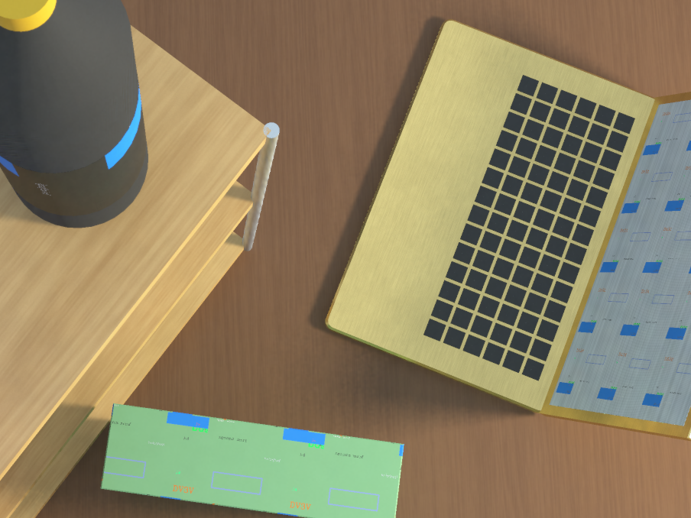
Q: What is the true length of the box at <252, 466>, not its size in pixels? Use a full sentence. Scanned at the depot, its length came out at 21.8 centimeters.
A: The longest visible dimension of the box at <252, 466> is 21.8 centimeters.
